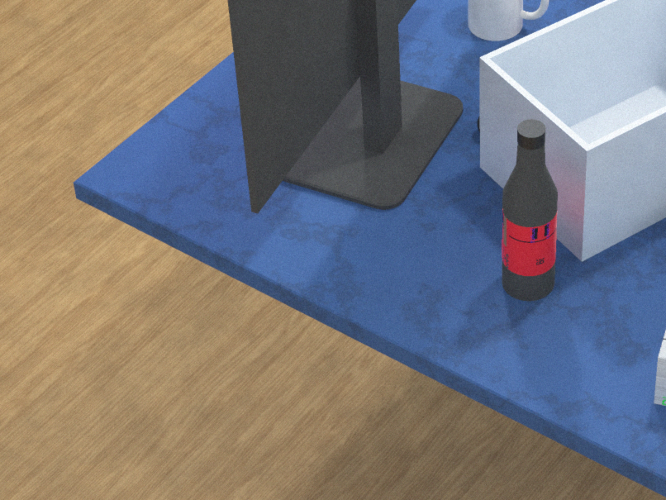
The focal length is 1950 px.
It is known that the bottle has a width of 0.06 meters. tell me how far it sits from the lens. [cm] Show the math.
True size = 6.0 cm (your figure)
Endpoints: (502, 209), (556, 210)
Size in pixels = sqrt((556 - 502)^2 + (210 - 209)^2) = 54 px
Depth = focal length * true size / size in pixels = 1950 * 6.0 / 54 = 216.7 cm
